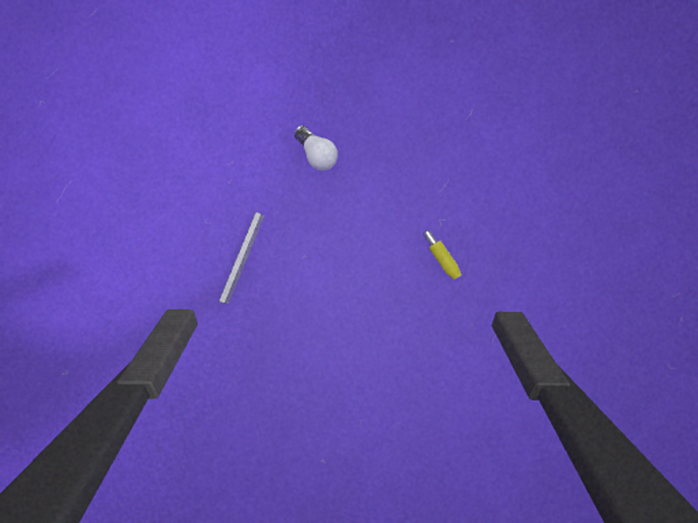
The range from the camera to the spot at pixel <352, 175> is 25.8 cm.
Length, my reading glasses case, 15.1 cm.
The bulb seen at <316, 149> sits 23.8 cm from the camera.
